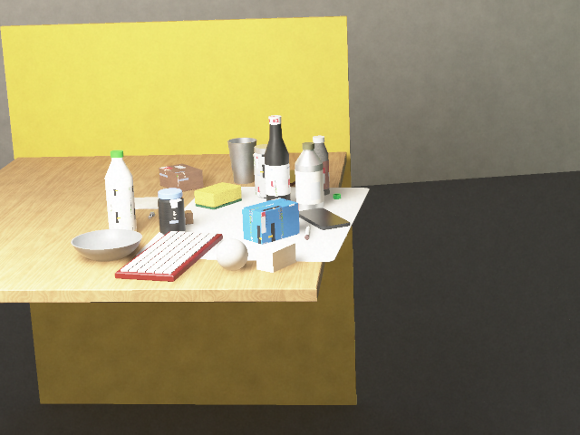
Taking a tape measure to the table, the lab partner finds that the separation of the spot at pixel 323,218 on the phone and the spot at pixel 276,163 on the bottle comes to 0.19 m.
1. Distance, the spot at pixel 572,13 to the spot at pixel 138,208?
4.07 m
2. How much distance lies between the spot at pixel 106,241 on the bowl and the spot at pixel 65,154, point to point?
1.04 m
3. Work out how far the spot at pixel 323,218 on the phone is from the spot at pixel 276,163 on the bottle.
0.19 m
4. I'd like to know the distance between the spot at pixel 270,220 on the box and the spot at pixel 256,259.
0.2 m
